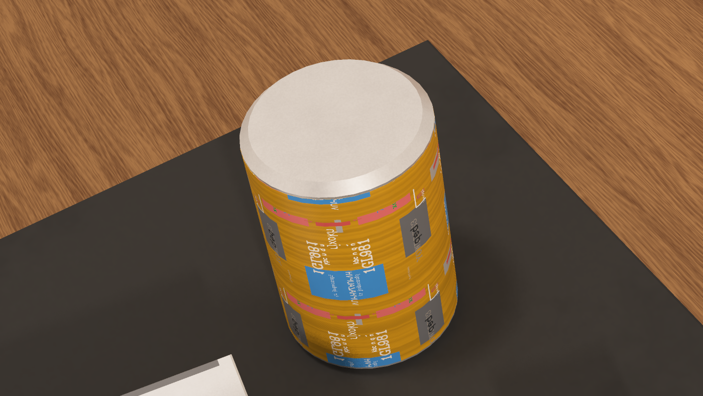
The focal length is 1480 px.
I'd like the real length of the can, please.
around 12.6 centimetres
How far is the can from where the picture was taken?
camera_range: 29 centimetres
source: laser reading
29 centimetres
